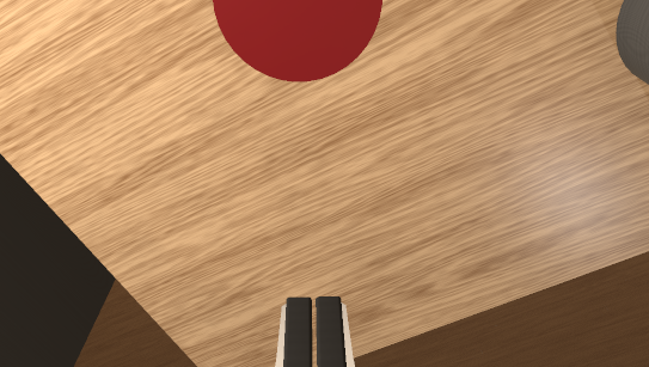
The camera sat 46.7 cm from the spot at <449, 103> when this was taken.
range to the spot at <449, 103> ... 46.7 cm
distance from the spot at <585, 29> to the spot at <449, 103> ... 11.6 cm
